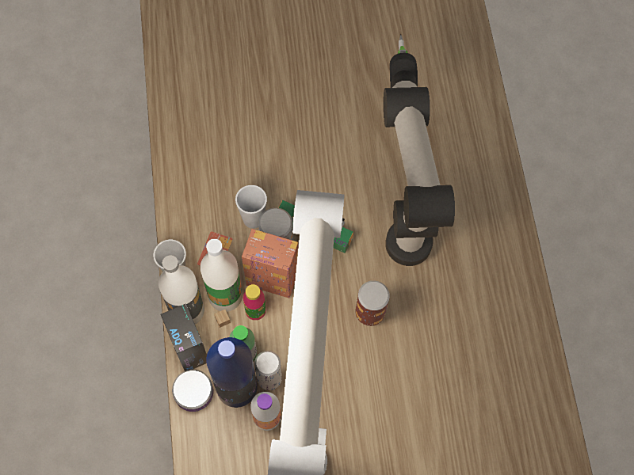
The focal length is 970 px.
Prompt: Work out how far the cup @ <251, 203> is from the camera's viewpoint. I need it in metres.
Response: 2.21 m

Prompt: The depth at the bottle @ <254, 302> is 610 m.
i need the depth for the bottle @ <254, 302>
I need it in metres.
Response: It looks closer to 2.05 m, so I'd double-check that 610 m.

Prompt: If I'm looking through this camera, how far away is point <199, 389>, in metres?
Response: 2.05 m

